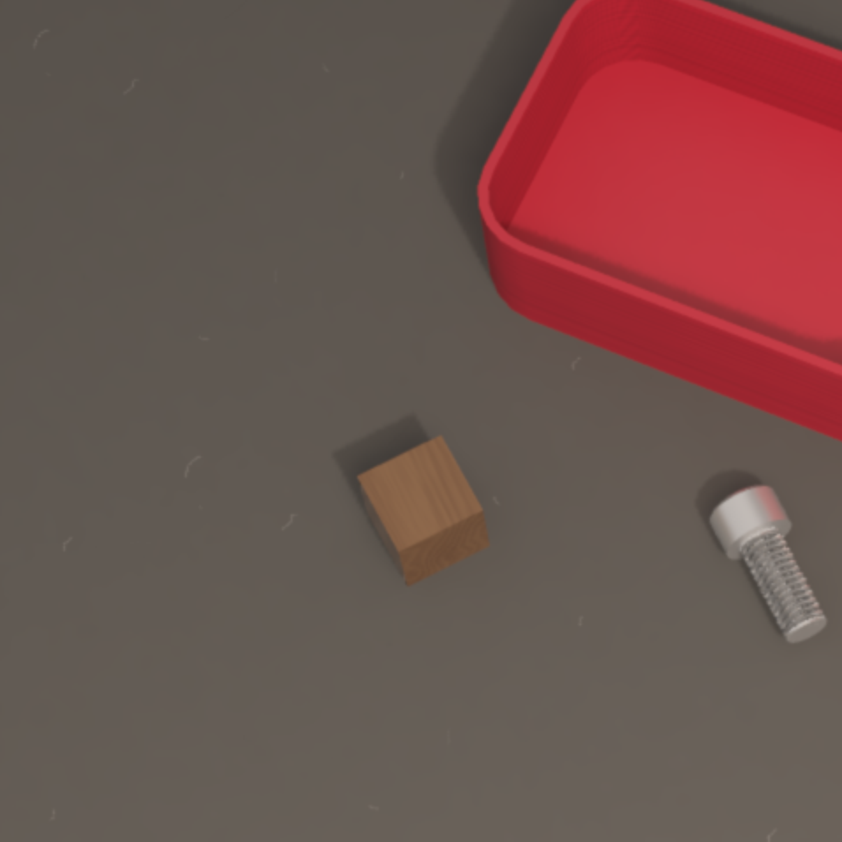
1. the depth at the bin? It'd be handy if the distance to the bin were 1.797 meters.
1.183 meters
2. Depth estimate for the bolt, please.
1.108 meters
